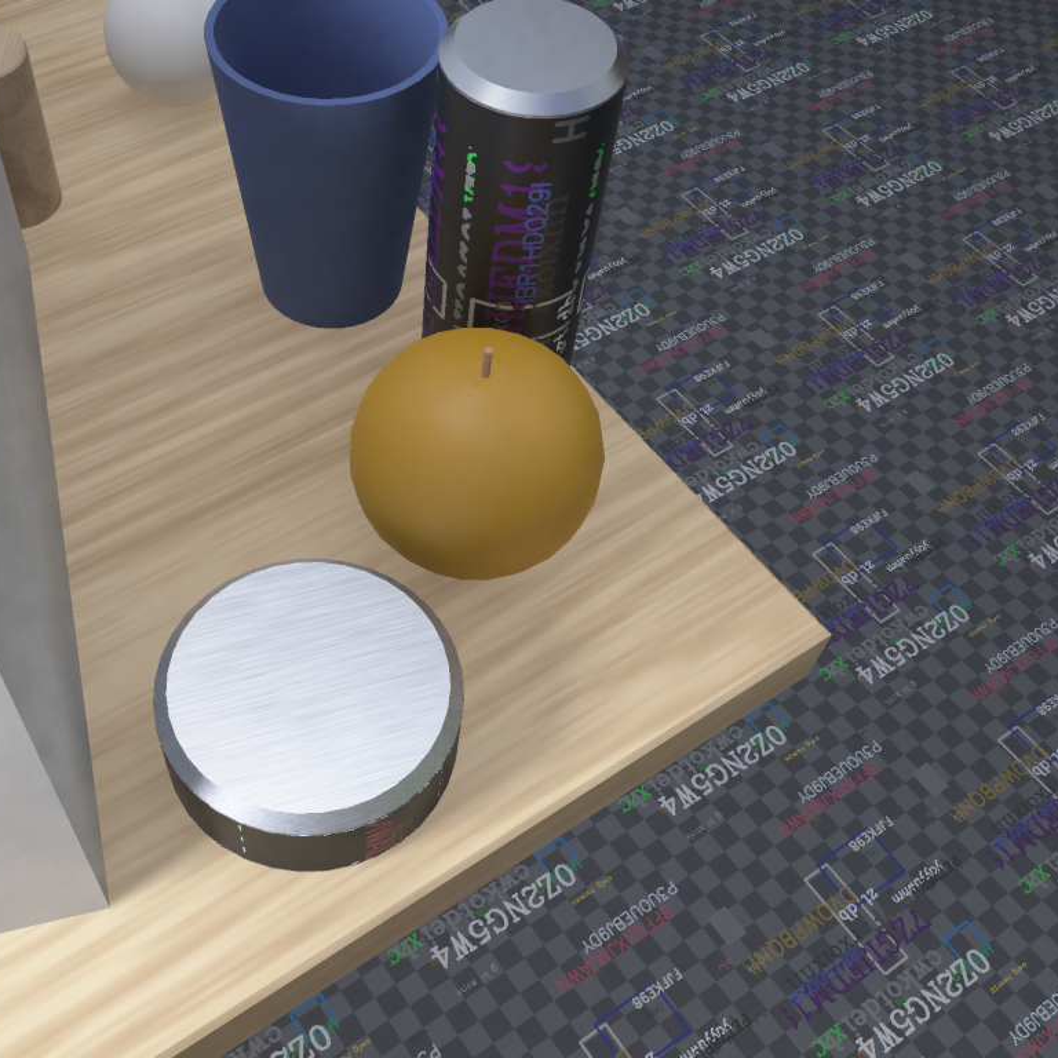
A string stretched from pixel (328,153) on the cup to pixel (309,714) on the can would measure 17.4 cm.
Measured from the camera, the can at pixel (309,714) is 34.3 cm away.
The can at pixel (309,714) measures 8.2 cm across.
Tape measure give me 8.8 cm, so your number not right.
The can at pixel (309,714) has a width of 8.8 cm.
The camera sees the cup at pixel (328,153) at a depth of 42.4 cm.
